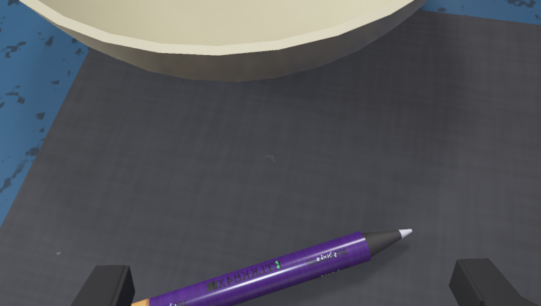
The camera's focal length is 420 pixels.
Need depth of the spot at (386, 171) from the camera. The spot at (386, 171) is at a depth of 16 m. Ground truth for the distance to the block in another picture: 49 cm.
Roughly 15.8 cm. The 16 m figure must have the wrong number or unit.
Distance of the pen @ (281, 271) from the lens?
13.4 cm
